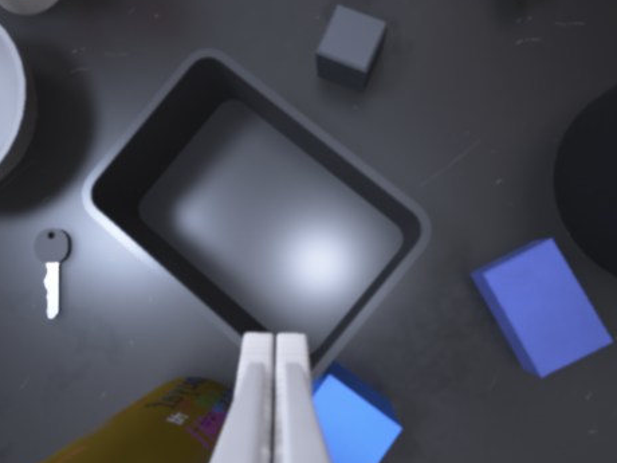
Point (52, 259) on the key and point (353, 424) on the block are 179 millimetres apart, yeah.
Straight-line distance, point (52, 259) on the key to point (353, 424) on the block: 179 millimetres.
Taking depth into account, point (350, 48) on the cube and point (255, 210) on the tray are 92 millimetres apart.
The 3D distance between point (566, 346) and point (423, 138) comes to 120 millimetres.
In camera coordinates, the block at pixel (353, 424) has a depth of 172 millimetres.
